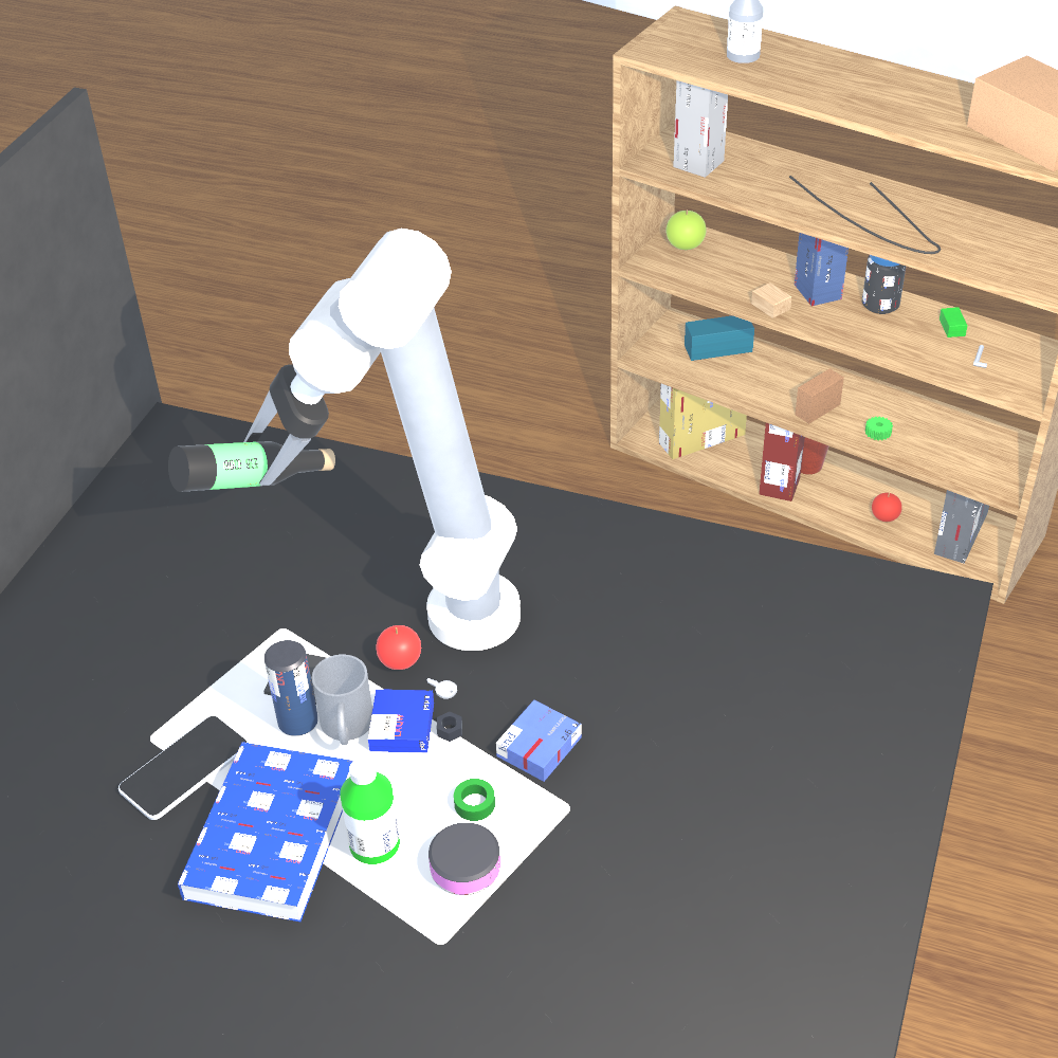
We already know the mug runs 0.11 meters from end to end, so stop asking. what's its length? 0.11 meters
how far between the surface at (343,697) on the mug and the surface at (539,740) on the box approx. 0.25 meters
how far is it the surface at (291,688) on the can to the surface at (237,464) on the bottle approx. 0.32 meters
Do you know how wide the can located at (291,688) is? approx. 0.05 meters
